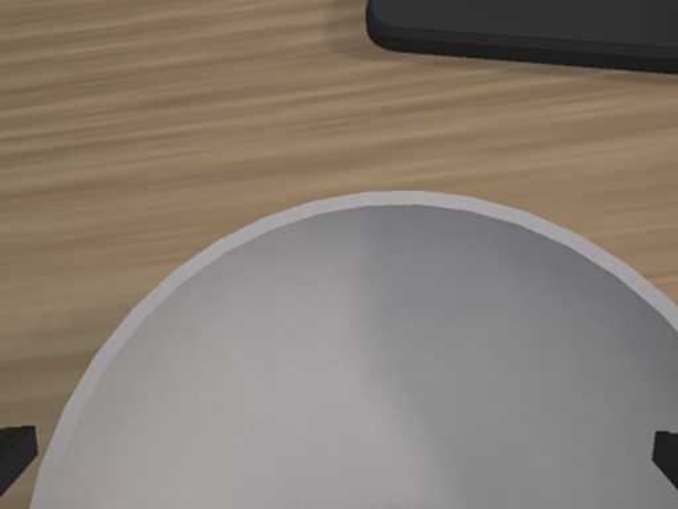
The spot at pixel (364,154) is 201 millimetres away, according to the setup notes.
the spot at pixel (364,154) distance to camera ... 201 millimetres
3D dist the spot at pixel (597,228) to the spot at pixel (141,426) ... 132 millimetres
